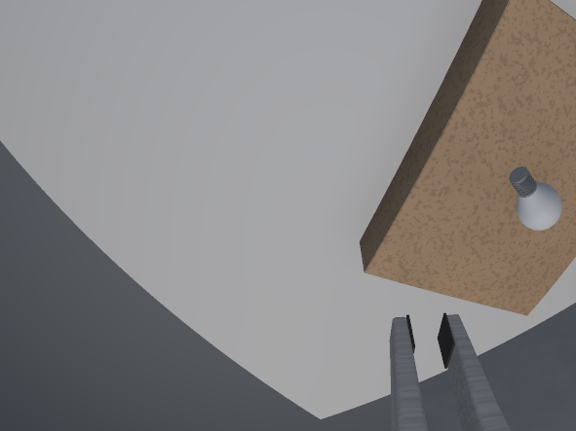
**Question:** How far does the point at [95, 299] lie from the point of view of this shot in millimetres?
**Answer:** 1516 mm

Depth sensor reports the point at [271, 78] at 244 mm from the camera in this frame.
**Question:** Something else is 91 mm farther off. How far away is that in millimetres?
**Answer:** 335 mm

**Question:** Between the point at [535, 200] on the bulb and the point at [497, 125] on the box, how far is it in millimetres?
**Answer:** 52 mm

